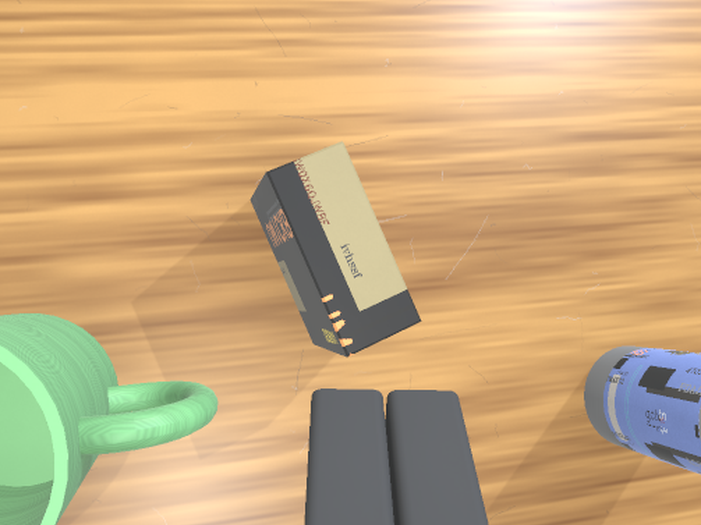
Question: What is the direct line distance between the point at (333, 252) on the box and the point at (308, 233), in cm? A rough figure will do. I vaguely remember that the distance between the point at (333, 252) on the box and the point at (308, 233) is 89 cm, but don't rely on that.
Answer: 1 cm

